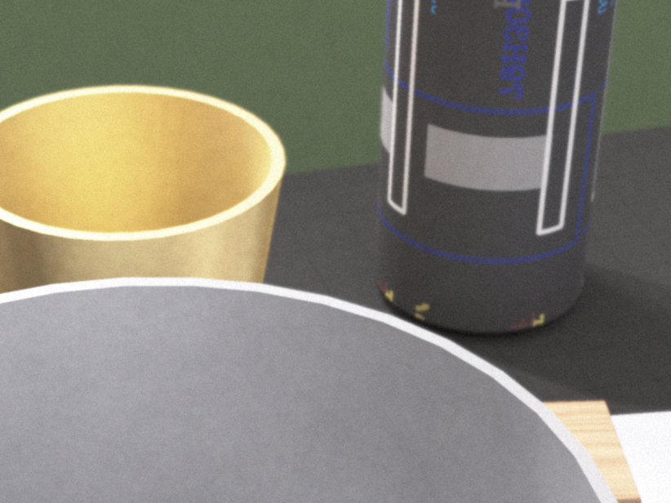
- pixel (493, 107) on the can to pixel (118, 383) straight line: 15.5 cm
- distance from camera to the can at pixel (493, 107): 48.6 cm
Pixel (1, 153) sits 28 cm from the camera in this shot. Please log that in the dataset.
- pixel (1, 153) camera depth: 28 cm
